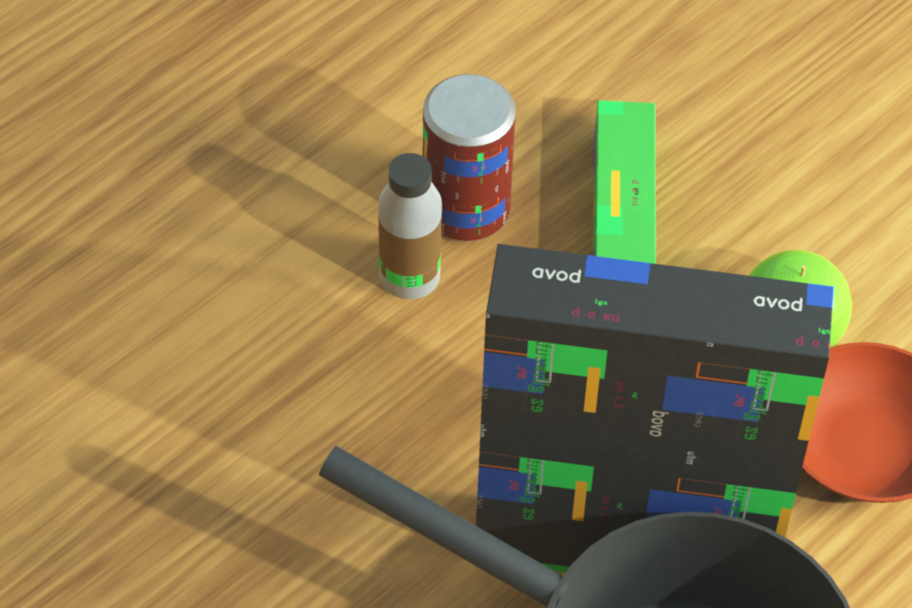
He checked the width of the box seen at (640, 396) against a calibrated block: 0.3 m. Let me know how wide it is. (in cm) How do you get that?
Physical size ≈ 30.0 cm (given)
Answer: 30.0 cm
